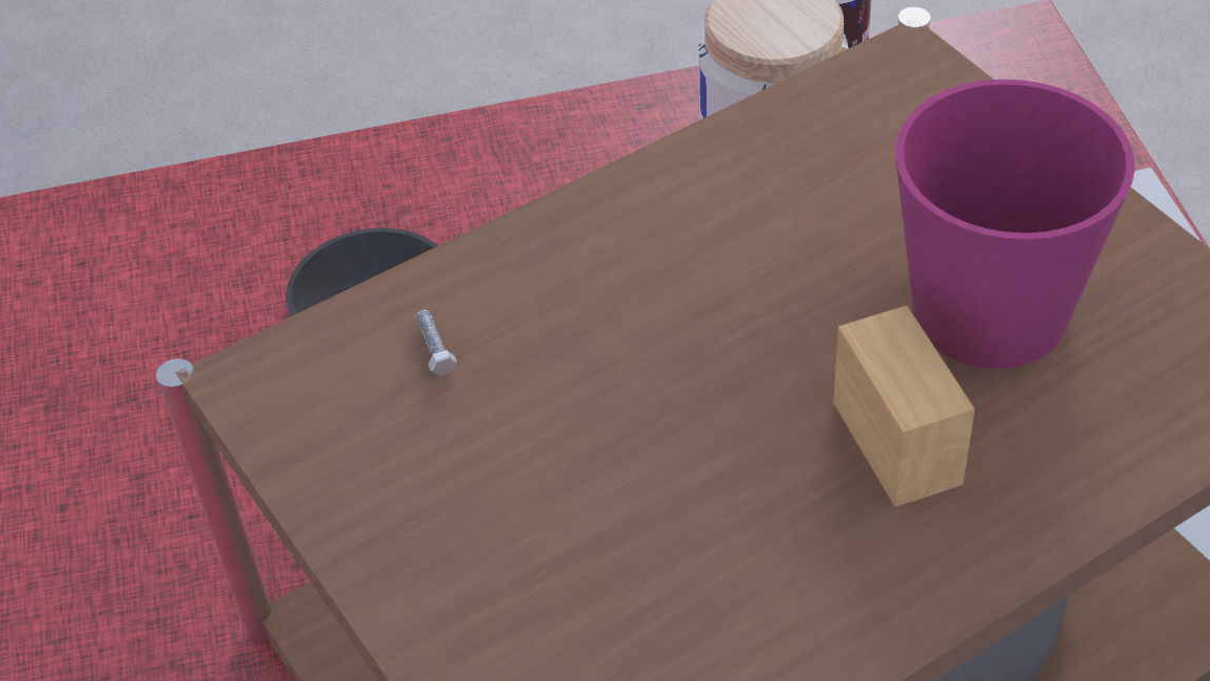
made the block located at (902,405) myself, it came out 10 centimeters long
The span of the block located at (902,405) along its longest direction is 10 centimeters.
